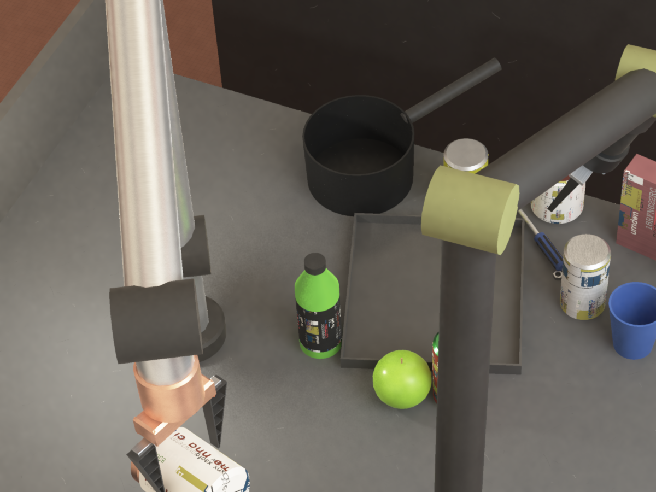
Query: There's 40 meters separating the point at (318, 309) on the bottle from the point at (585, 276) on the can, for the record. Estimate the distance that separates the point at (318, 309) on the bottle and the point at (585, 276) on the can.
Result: 40 meters can't be right. It looks like about 0.38 meters.
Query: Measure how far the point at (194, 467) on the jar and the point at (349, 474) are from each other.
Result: 0.44 meters.
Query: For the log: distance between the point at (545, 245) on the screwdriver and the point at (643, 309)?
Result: 0.2 meters.
